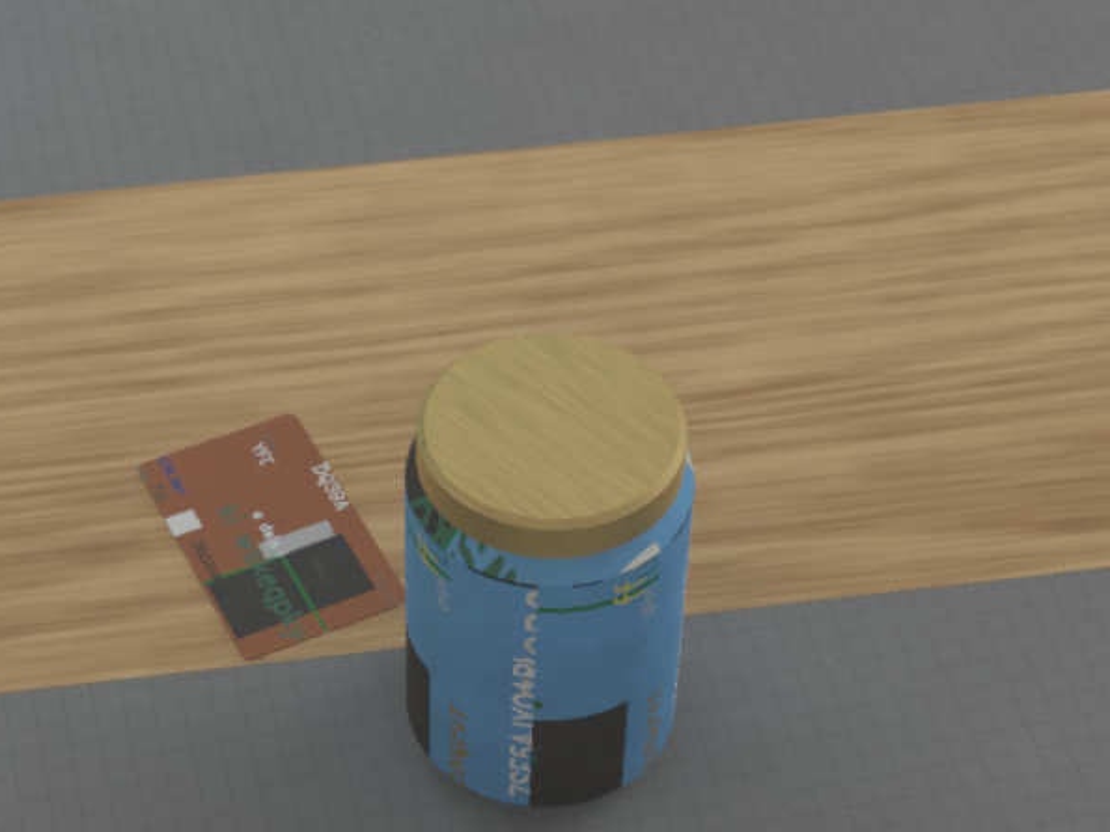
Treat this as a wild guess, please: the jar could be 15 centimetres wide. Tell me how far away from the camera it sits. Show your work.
True size ≈ 7.4 cm
Opposite edges: (405, 569), (685, 569)
Size in pixels = 685 - 405 = 280 px
Focal length ≈ 3110 px
Distance from the camera = focal length · true size / size in pixels = 3110 · 7.4 / 280 = 82.2 cm
